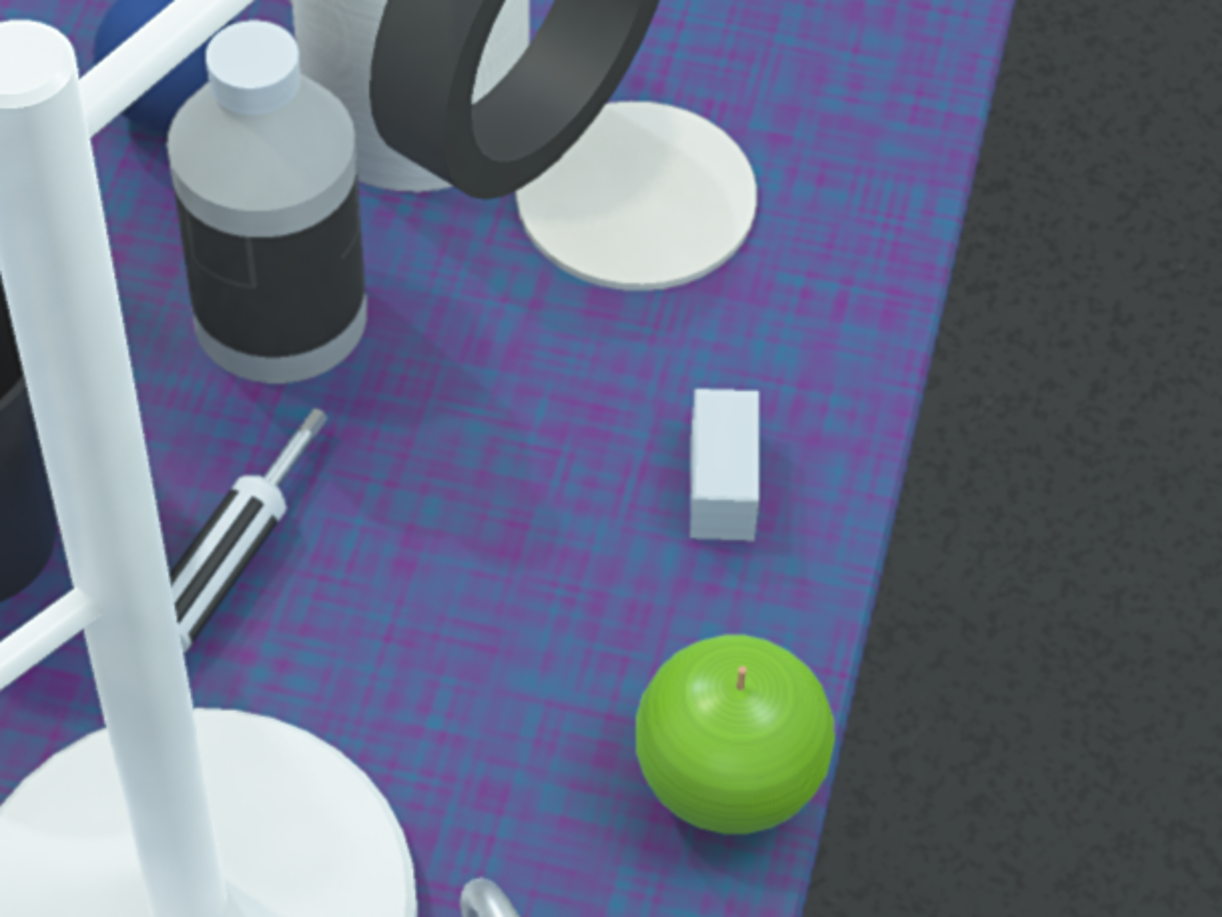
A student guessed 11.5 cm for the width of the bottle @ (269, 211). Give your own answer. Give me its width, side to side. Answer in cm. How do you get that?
Depth: about 98.0 cm
Edges: (177, 209), (357, 194)
Size in the image = sqrt((357 - 177)^2 + (209 - 194)^2) = 181 px
Focal length: about 2870 px
True size = depth * size in the image / focal length = 98.0 * 181 / 2870 = 6.2 cm
